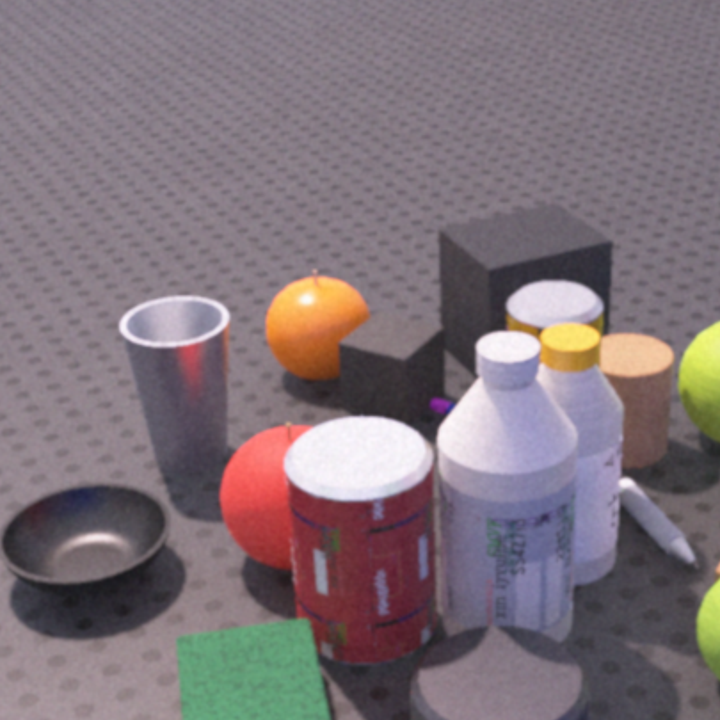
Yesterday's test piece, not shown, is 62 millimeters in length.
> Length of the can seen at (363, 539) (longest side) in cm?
~12.5 centimetres.
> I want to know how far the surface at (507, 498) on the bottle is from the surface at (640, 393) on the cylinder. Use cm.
~20.5 centimetres.
